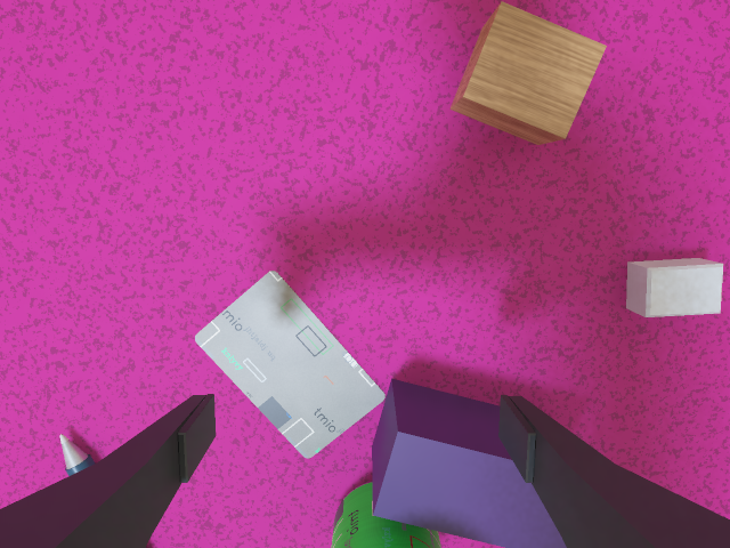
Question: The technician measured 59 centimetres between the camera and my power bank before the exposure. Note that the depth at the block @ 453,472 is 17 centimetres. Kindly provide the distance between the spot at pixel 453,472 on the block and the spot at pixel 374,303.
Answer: Around 7.2 centimetres.

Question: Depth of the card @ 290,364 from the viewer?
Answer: Around 21.2 centimetres.

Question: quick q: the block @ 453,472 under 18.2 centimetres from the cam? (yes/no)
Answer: Yes.

